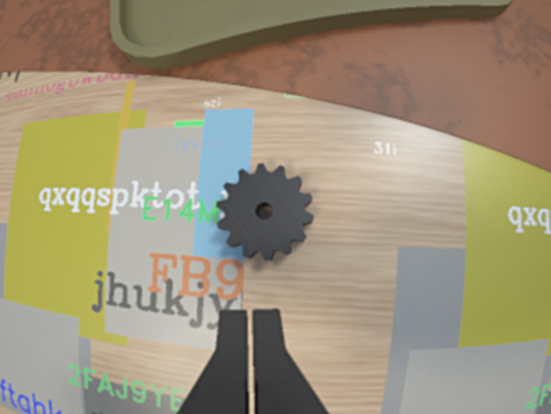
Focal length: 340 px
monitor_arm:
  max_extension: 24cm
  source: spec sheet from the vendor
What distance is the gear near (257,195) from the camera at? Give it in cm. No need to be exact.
14cm.
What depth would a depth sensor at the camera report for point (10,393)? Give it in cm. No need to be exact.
15cm or so.
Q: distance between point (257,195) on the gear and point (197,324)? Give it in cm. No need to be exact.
roughly 7cm
